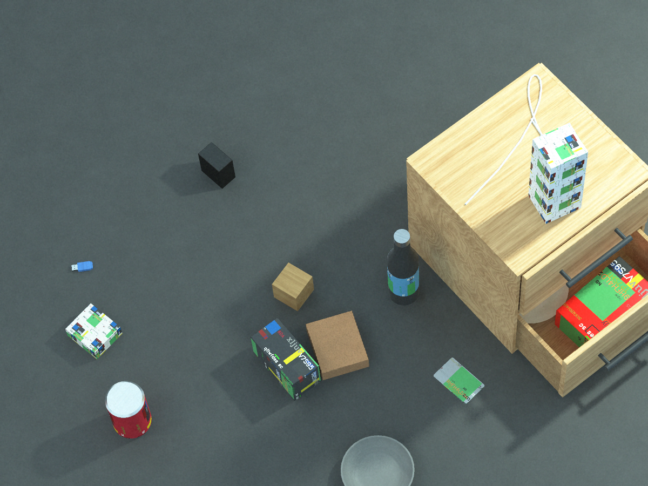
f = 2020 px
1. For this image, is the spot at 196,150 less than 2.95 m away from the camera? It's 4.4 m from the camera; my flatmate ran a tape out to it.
No.
